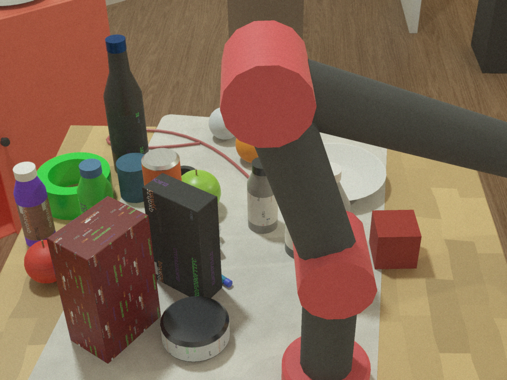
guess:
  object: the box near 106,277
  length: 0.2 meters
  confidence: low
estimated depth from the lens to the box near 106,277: 0.837 meters
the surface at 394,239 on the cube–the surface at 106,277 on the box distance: 0.392 meters
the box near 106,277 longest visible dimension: 0.183 meters
